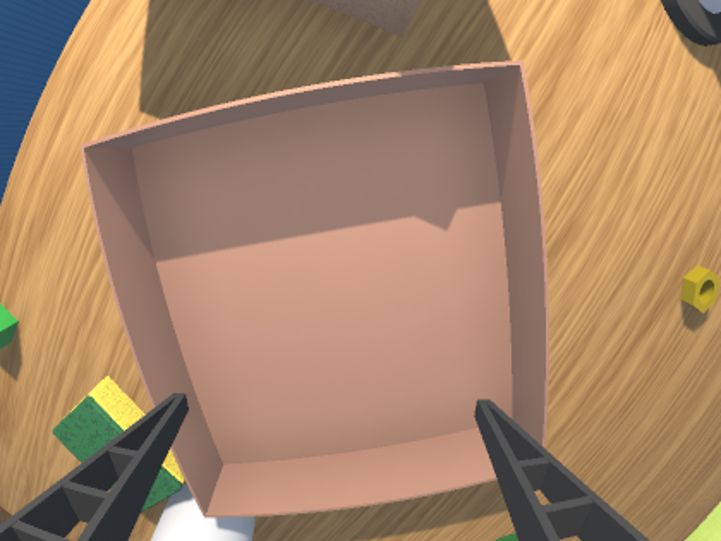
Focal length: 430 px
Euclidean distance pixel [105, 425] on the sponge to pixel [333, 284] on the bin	7.5 inches
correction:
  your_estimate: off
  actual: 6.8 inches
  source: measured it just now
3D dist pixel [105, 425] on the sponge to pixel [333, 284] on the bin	6.8 inches
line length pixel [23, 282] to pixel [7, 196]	2.4 inches
